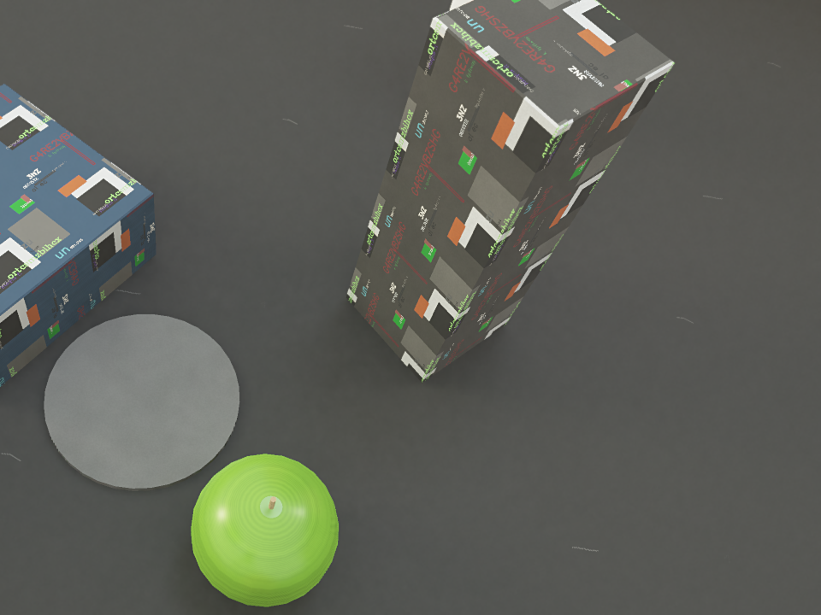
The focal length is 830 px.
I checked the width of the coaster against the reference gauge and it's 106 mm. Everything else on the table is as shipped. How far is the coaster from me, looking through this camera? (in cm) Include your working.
Physical span ≈ 10.6 cm (given)
Edges: (44, 402), (239, 402)
Span in the image = 239 - 44 = 195 px
Distance = focal length * physical span / span in the image = 830 * 10.6 / 195 = 45.1 cm
